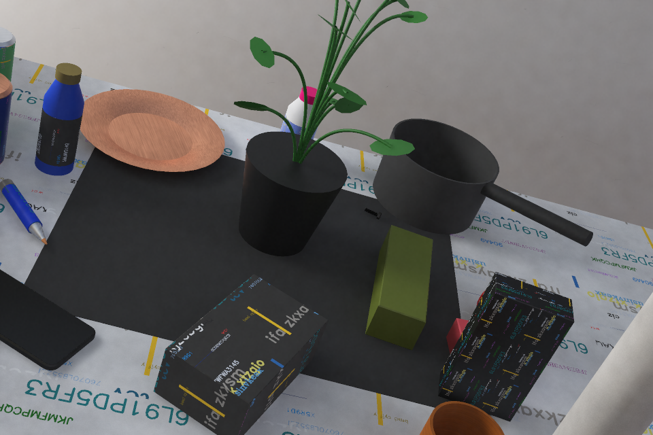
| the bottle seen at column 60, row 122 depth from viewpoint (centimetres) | 106.8 |
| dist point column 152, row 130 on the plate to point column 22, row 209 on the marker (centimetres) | 28.8 |
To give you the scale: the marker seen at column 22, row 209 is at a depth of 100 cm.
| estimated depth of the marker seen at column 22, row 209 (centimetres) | 100 |
